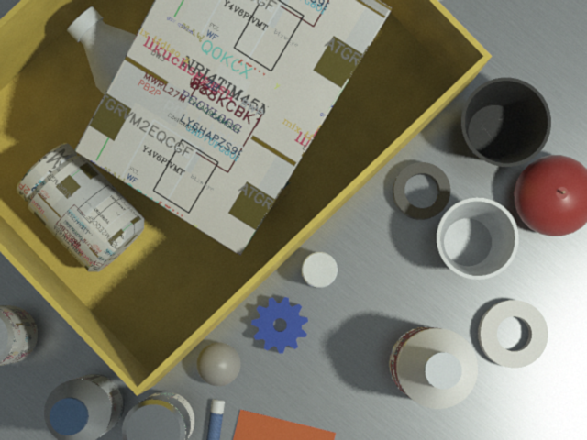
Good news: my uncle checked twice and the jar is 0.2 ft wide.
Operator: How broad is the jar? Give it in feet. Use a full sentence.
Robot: The physical width of the jar comes out to 0.2 ft.
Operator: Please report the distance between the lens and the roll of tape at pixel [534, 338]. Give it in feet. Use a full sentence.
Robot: Relative to the camera, the roll of tape at pixel [534, 338] sits at a depth of 4.2 ft.
